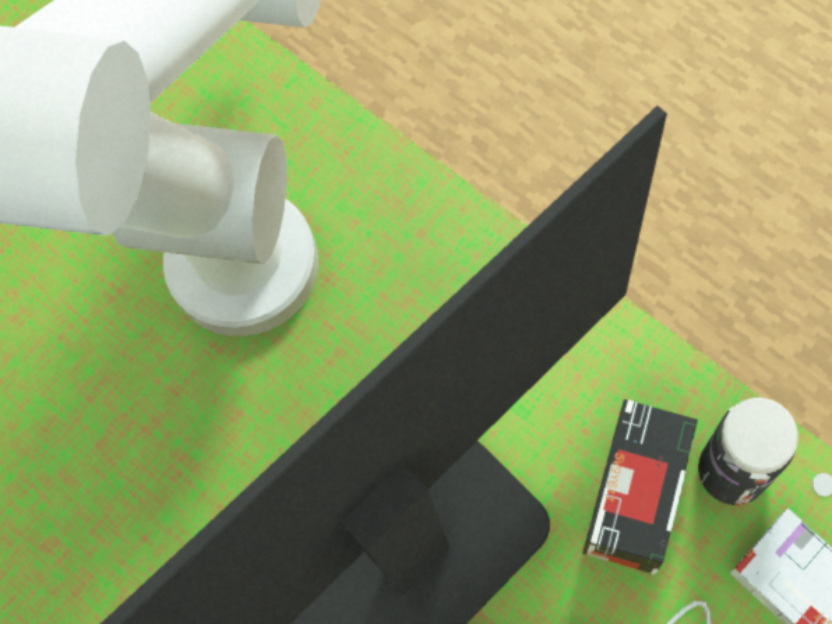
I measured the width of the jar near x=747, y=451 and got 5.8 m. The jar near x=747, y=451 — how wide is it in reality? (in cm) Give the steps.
5.8 m can't be right, so I'll go by the picture.
Depth ≈ 99.3 cm
Opposite edges: (718, 425), (775, 477)
Size in pixels = √((775 - 718)² + (477 - 425)²) = 77 px
Focal length ≈ 1270 px
True size = depth · size in pixels / focal length = 99.3 · 77 / 1270 = 6.0 cm
